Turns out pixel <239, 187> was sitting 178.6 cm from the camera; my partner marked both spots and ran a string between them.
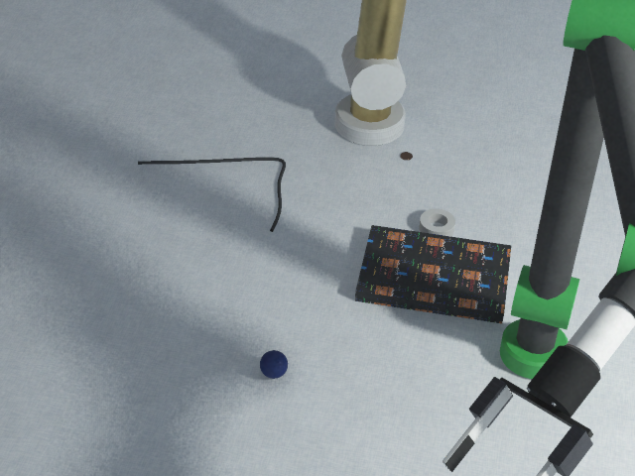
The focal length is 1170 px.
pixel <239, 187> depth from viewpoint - 178.6 cm.
